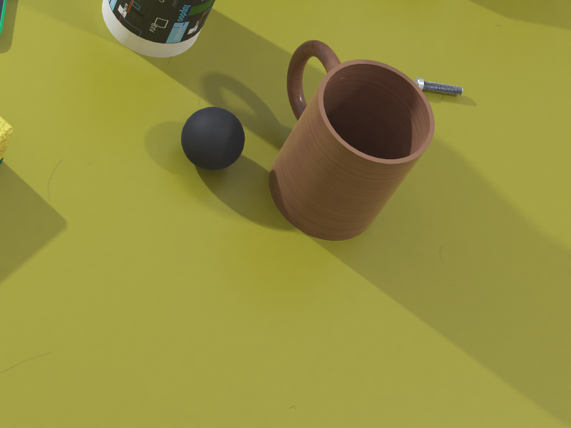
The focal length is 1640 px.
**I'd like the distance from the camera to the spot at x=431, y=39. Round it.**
111 cm.

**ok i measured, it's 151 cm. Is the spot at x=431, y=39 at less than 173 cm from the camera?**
Yes.

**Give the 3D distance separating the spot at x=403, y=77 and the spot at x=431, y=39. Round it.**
21 cm.

